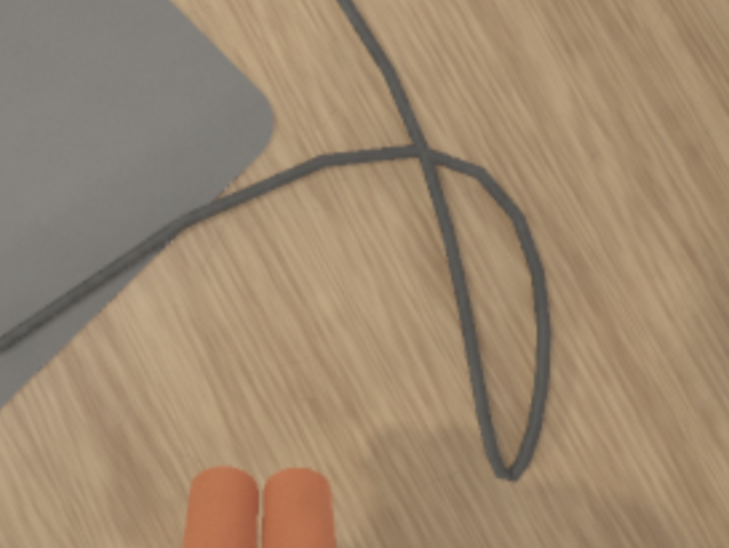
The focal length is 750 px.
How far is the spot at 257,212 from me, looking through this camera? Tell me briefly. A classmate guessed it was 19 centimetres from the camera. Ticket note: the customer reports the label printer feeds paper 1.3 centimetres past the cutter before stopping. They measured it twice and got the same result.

Somewhere near 21 centimetres.

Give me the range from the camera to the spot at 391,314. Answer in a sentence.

It's roughly 22 centimetres from the lens.

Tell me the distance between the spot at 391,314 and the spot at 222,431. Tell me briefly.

roughly 6 centimetres

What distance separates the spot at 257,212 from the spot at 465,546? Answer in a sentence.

That's roughly 11 centimetres.

